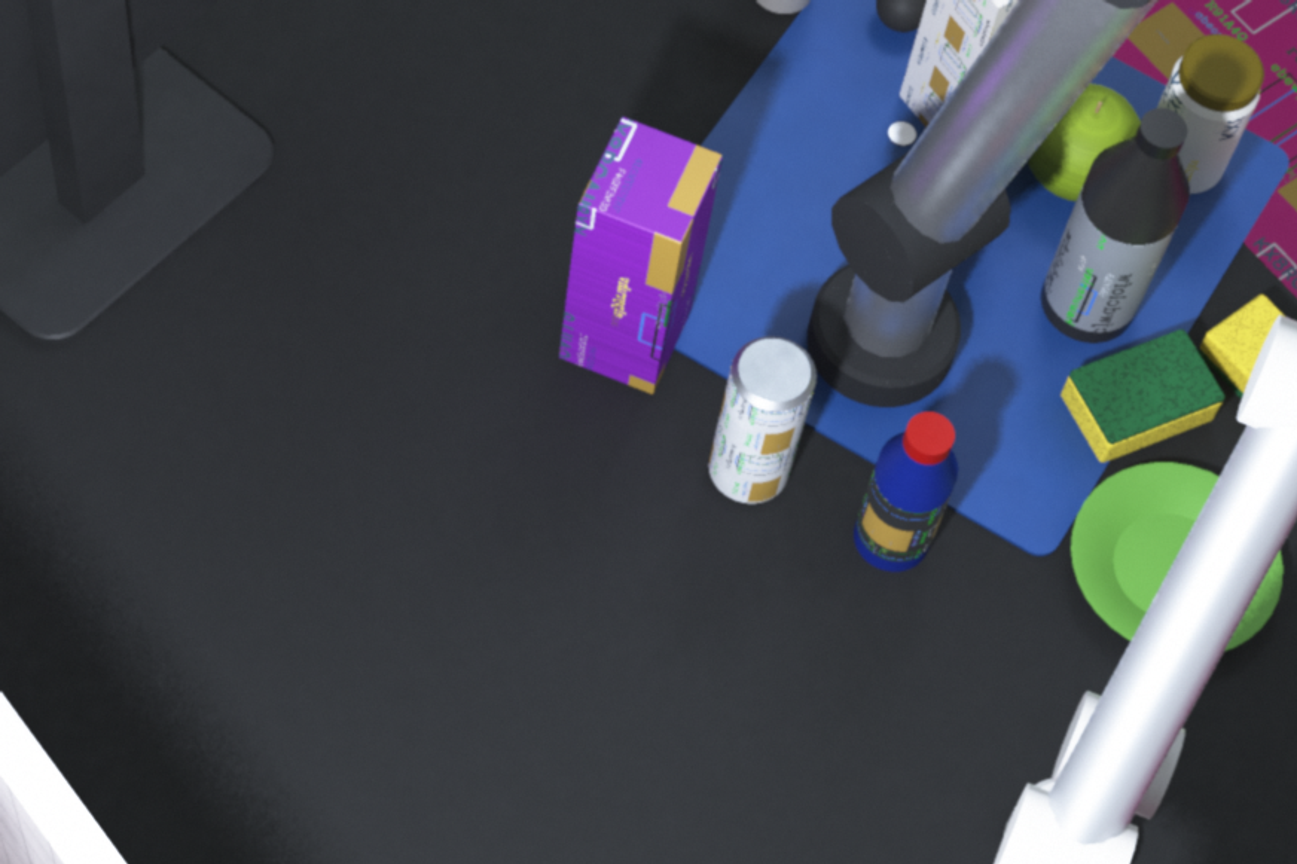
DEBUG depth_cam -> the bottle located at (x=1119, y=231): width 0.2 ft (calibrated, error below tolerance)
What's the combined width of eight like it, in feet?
1.6 ft

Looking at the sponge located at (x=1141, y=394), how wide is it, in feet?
0.2 ft

